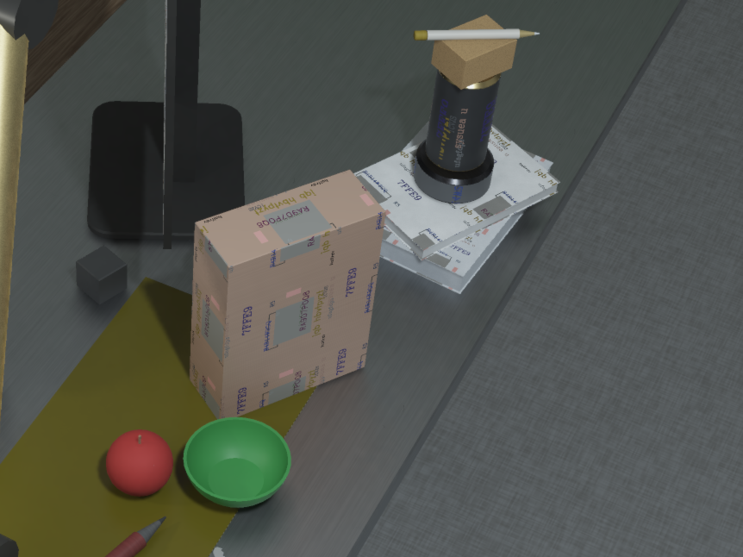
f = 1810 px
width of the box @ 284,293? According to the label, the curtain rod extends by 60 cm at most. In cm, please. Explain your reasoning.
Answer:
Distance from the camera ≈ 173.3 cm
Edges: (191, 328), (378, 264)
Size in the image = √((378 - 191)² + (328 - 264)²) = 198 px
True size = distance from the camera × size in the image / focal length = 173.3 × 198 / 1810 = 19.0 cm
